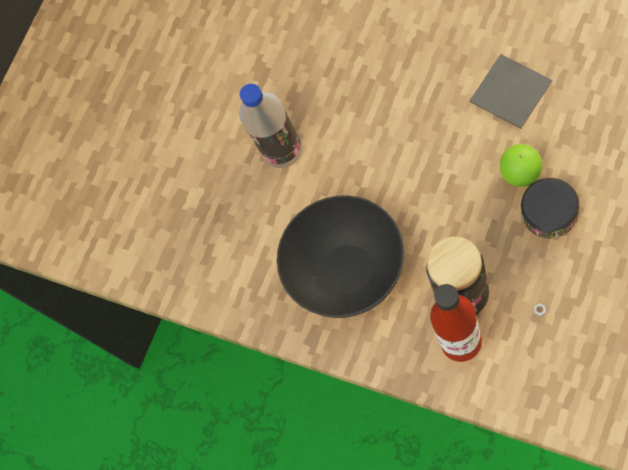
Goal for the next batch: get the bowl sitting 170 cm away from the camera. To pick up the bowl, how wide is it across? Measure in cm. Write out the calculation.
Distance from the camera ≈ 150.5 cm
Endpoints: (276, 256), (403, 256)
Apparent size = 403 − 276 = 127 px
Focal length ≈ 1040 px
Real size = distance from the camera × apparent size / focal length = 150.5 × 127 / 1040 = 18.4 cm
